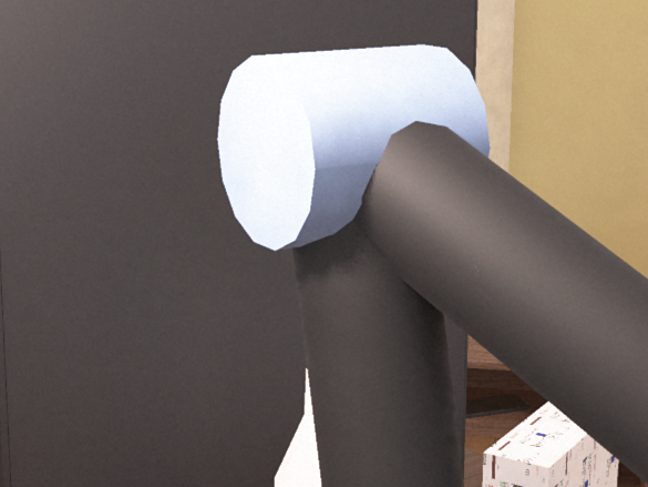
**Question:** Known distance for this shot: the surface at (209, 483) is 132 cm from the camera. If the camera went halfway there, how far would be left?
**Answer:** 66 cm.

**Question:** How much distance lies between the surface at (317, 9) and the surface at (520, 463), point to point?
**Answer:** Roughly 44 cm.

